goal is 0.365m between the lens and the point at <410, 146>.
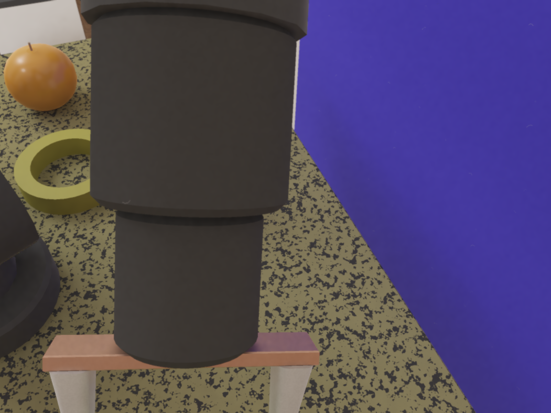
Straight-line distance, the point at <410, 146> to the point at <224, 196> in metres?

~0.562m.

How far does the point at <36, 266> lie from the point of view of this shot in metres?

~0.478m.

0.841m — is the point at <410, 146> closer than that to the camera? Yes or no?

Yes.

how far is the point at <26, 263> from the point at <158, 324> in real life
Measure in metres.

~0.346m.

